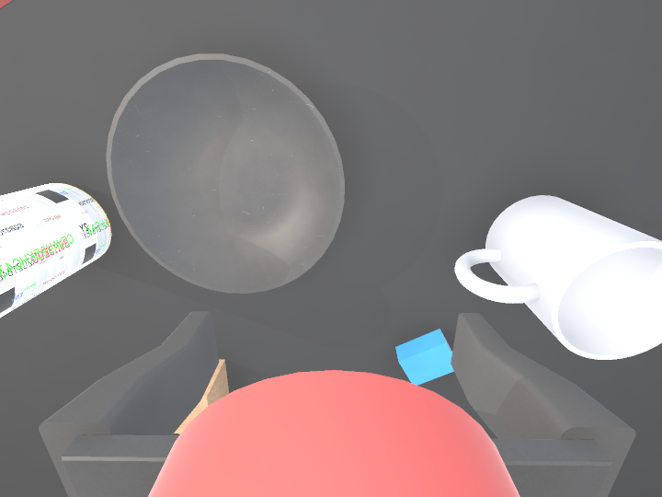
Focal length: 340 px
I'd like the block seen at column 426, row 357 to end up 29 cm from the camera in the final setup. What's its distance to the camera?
28.5 cm
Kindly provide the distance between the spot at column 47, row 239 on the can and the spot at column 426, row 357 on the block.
28.5 cm
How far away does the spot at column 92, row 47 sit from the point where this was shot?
22.3 cm
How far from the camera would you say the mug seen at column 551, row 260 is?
18.7 cm
